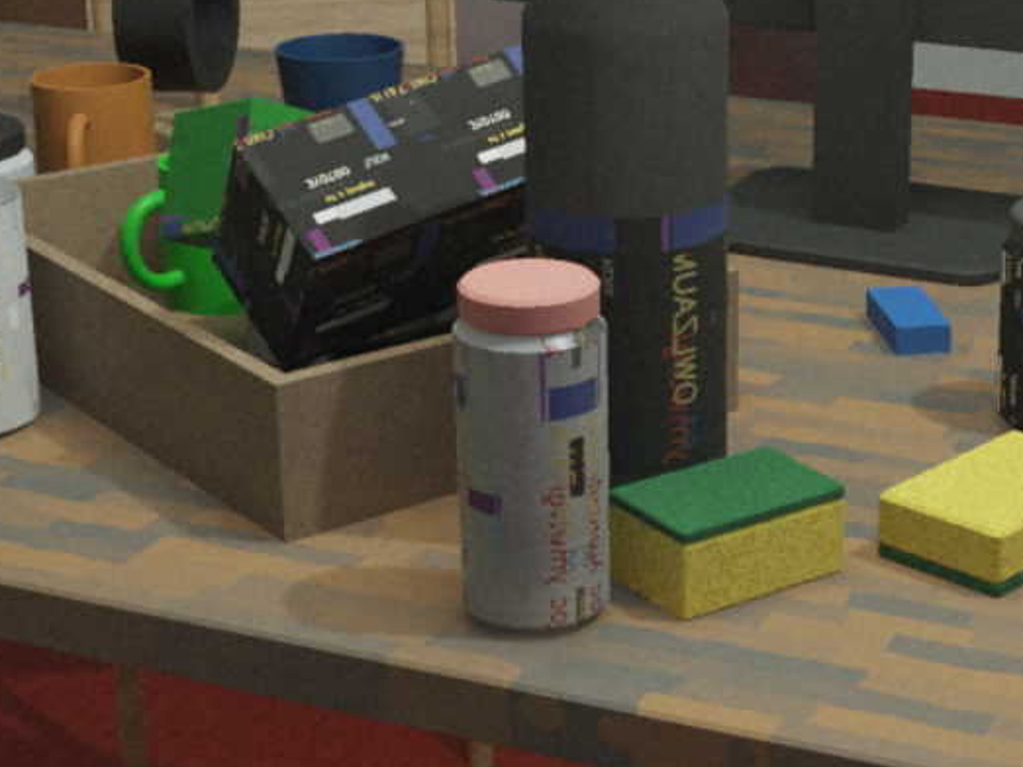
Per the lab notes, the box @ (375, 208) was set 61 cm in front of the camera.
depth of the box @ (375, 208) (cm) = 61
